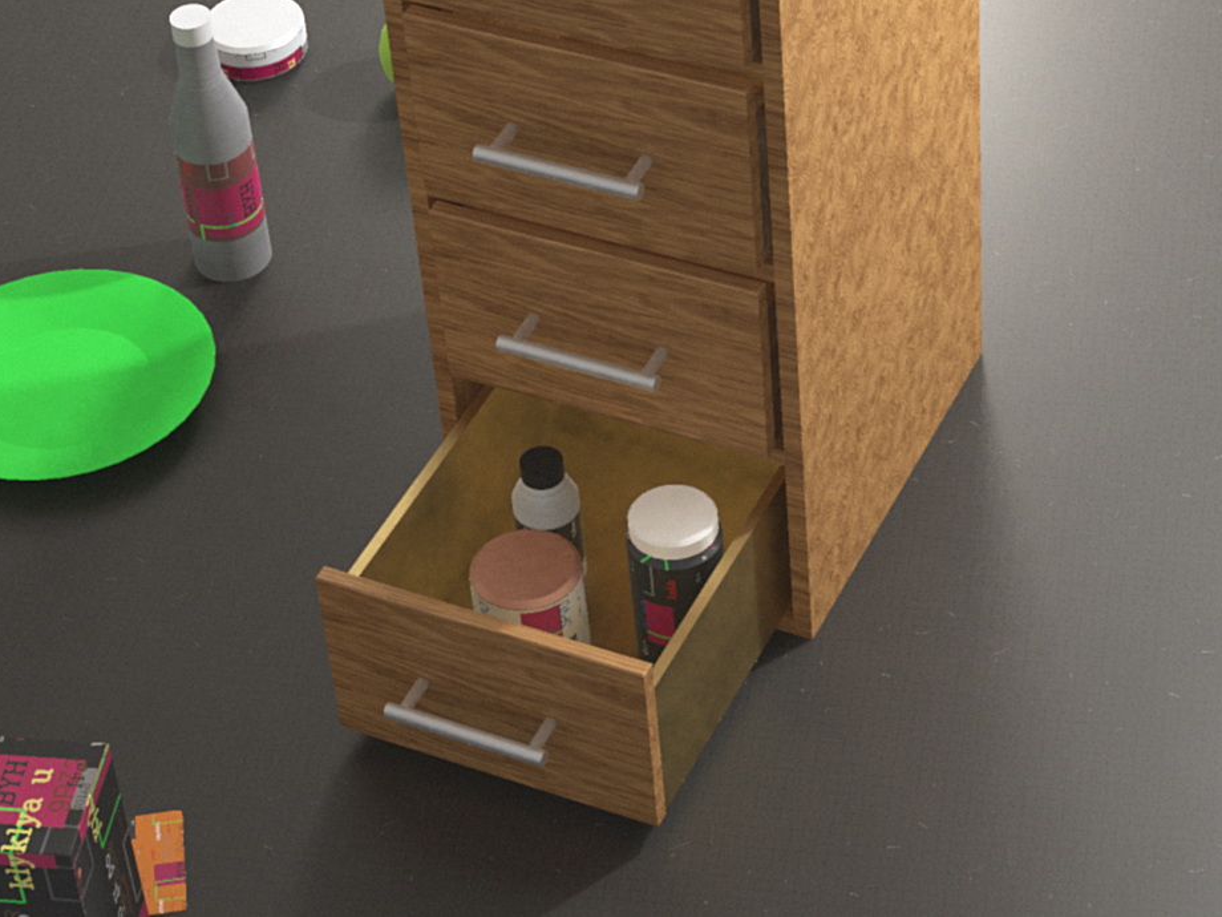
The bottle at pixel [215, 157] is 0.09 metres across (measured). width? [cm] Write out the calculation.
Real size ≈ 9.0 cm (your figure)
So the width is 9.0 cm.
